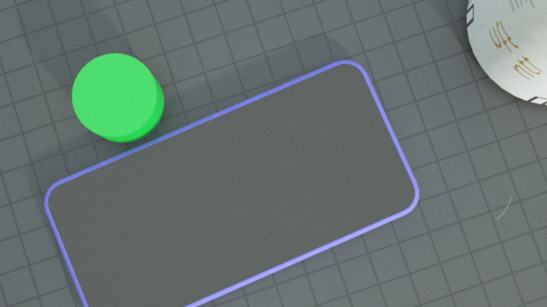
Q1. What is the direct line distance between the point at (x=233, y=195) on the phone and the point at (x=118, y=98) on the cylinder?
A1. 6.3 cm

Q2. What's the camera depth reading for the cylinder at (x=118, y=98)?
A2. 31 cm

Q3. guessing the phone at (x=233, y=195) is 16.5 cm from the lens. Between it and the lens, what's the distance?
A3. 31.9 cm

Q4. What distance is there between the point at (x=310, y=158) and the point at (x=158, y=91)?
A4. 7 cm

